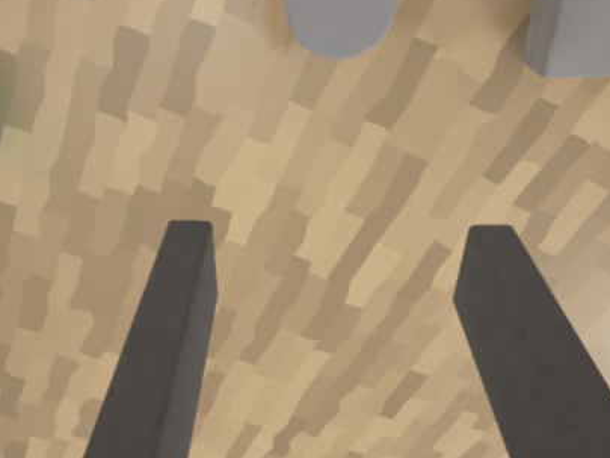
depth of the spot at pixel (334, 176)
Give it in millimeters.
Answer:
257mm
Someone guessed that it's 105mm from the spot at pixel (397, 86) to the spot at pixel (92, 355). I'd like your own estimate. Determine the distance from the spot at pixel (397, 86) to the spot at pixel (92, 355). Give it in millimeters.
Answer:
233mm
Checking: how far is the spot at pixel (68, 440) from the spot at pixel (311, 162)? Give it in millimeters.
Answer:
261mm
